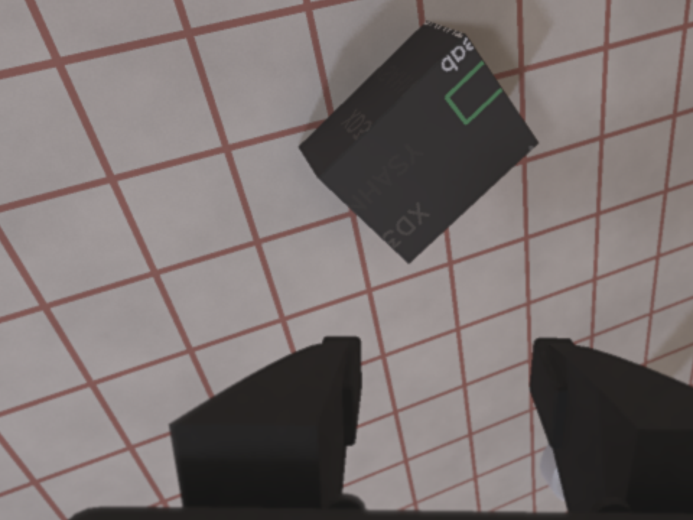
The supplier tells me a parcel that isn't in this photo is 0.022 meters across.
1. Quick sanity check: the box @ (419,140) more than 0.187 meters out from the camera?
yep
